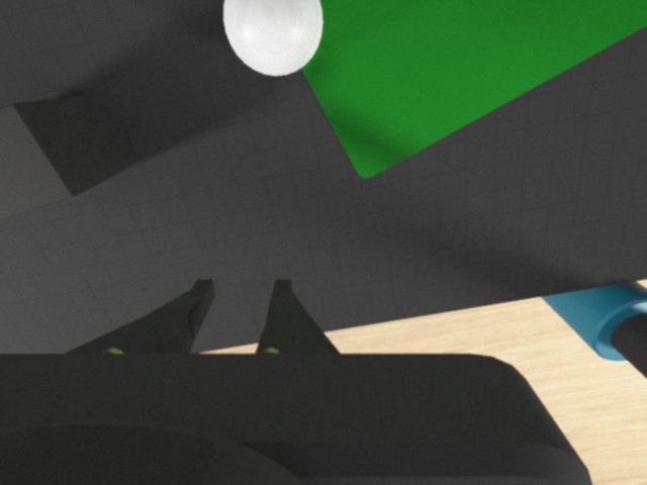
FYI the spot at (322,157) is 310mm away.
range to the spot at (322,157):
310mm
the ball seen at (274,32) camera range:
211mm
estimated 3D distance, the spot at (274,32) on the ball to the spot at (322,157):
115mm
